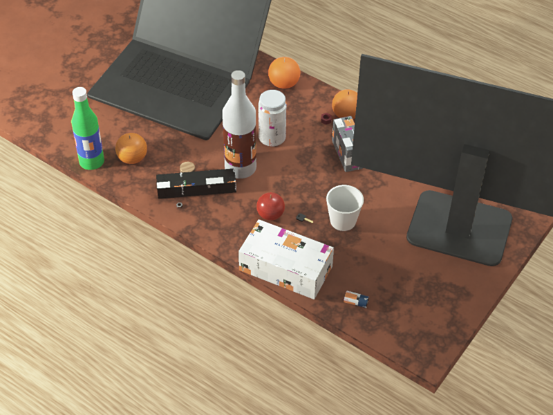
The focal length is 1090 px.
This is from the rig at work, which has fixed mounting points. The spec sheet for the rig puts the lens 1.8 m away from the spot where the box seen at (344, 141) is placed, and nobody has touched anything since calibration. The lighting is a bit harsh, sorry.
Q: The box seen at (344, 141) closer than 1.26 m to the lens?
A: nope
